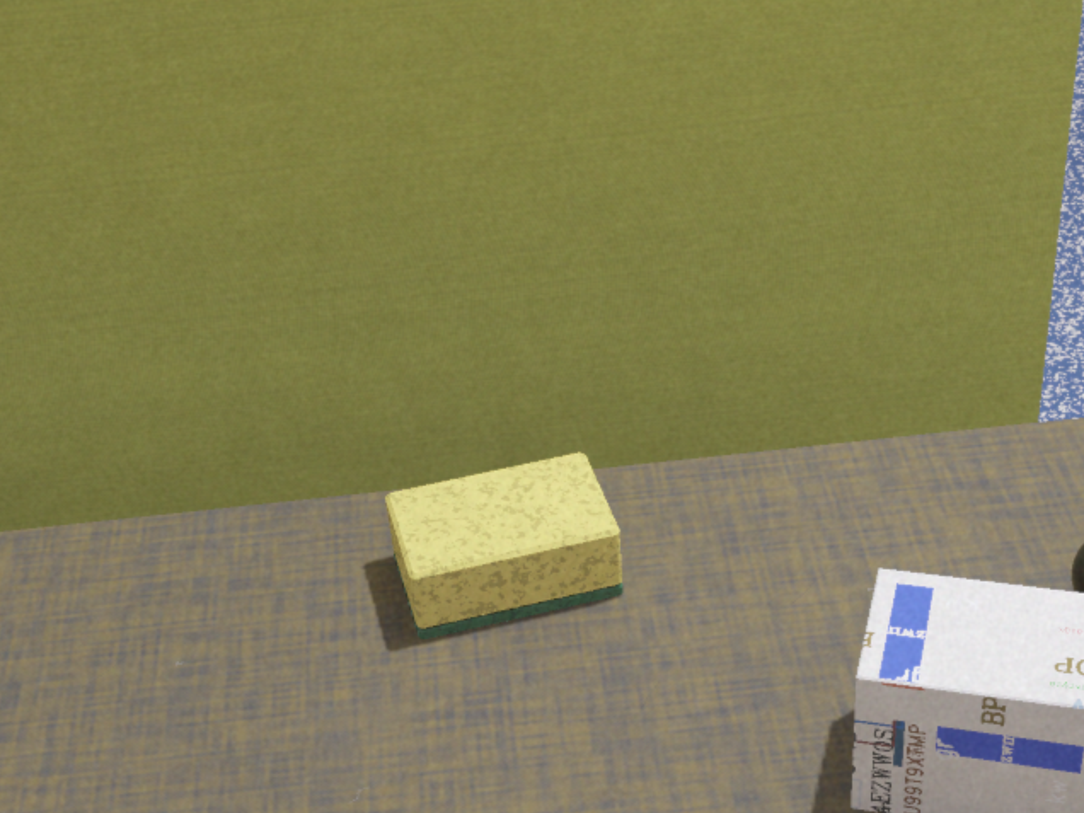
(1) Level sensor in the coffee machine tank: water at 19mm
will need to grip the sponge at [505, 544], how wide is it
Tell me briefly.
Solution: Somewhere near 70mm.
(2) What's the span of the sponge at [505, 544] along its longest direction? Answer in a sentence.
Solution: I'd put the sponge at [505, 544] at 100mm.
